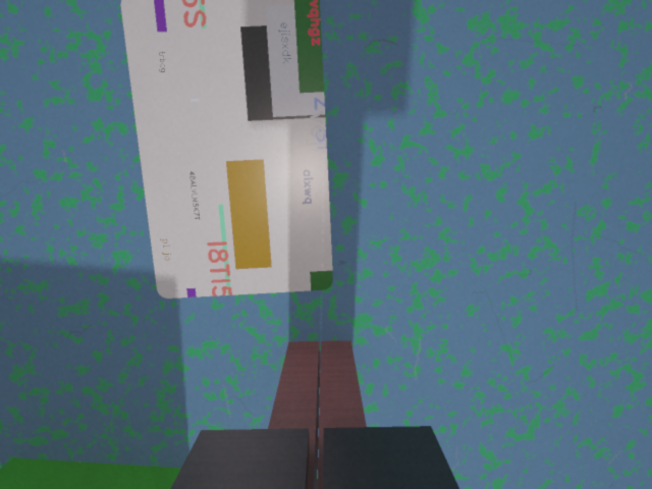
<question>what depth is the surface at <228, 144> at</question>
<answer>around 0.114 m</answer>
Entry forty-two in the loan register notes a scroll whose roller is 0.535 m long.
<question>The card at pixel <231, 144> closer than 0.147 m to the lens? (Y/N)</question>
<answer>Y</answer>
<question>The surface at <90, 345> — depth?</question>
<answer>around 0.124 m</answer>
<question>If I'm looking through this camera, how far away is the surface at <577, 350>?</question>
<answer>around 0.128 m</answer>
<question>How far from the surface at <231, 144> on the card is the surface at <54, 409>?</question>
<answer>around 0.103 m</answer>
